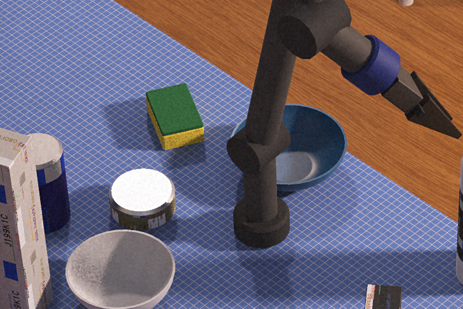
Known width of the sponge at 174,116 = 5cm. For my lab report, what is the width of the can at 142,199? 7cm
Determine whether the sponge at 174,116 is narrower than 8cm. yes
